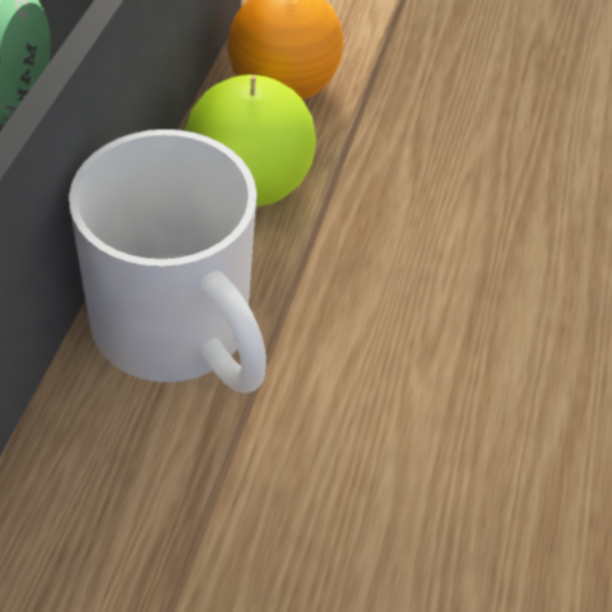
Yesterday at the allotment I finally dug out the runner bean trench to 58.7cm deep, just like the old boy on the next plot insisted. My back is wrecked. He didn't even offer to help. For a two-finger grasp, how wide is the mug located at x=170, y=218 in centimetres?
6.9cm.
